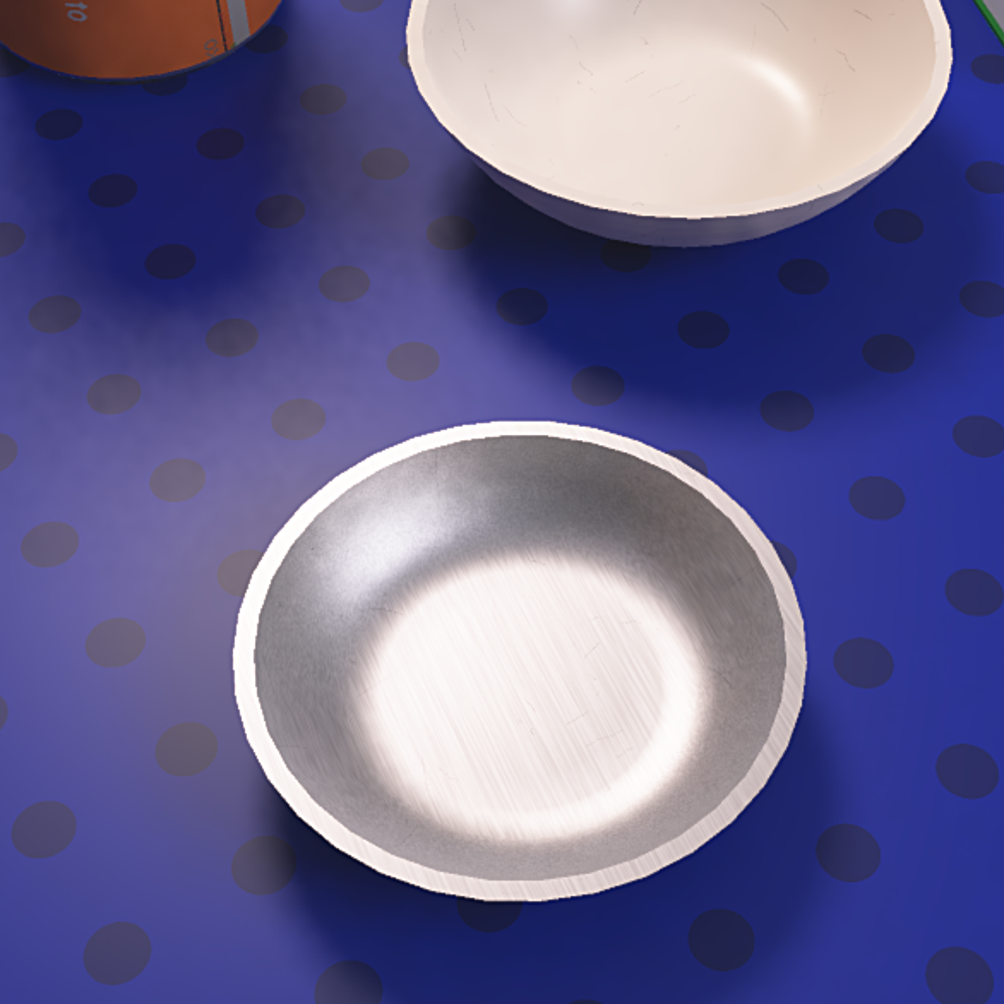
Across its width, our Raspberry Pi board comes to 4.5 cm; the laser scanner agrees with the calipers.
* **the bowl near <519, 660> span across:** 8.6 cm
